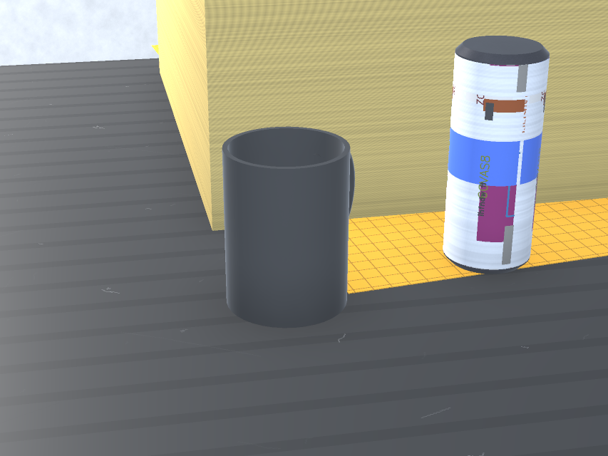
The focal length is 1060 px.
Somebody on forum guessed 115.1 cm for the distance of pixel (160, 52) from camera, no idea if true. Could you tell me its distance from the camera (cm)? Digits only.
101.9
